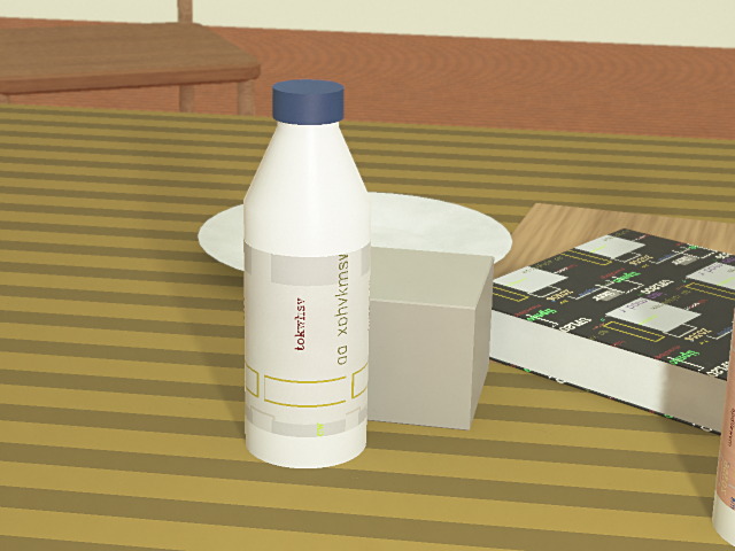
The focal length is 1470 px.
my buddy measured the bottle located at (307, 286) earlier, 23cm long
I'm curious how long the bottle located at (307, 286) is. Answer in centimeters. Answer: 23cm
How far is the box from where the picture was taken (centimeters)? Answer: about 91.7cm
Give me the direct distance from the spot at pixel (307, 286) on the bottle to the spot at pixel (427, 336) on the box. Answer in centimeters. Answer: about 11cm
